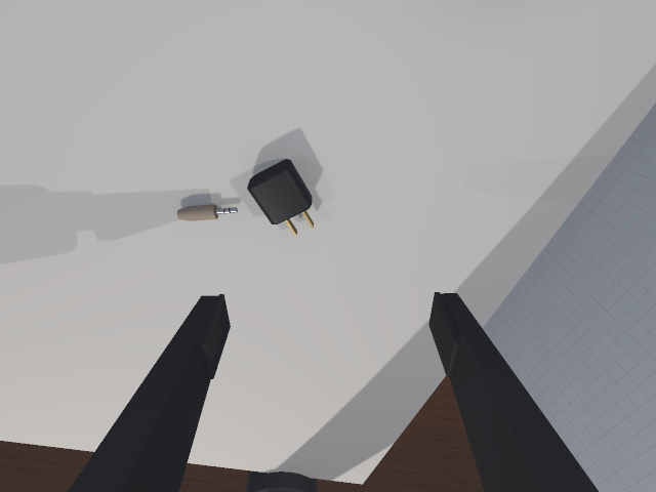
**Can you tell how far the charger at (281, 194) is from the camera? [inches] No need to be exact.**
9 inches

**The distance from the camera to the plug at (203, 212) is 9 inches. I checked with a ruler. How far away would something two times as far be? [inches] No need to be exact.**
18 inches

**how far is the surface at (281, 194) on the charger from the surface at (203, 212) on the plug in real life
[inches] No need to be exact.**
2 inches

